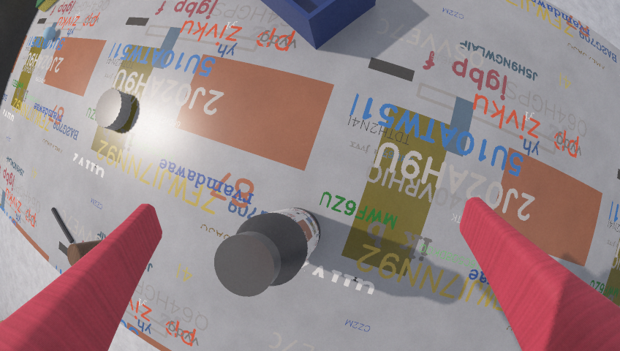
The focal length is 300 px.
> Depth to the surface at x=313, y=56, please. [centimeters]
27.2
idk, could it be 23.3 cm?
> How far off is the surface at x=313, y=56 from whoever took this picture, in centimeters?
27.2
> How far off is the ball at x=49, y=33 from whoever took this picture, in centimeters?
32.5
